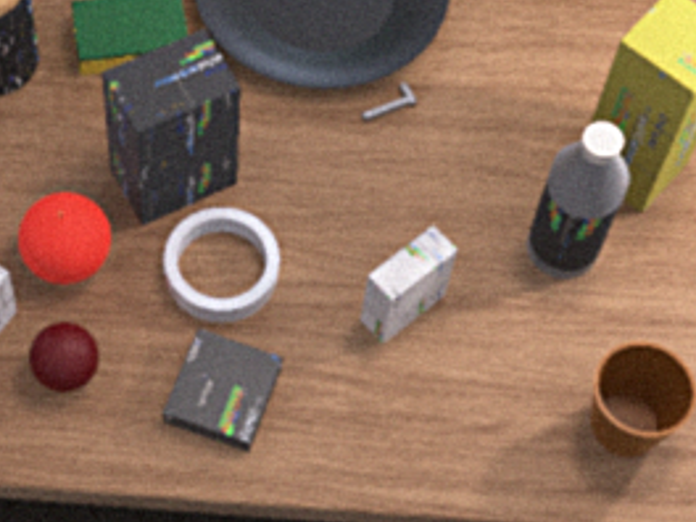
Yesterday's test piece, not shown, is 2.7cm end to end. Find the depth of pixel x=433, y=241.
144cm
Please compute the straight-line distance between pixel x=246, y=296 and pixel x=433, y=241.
16cm
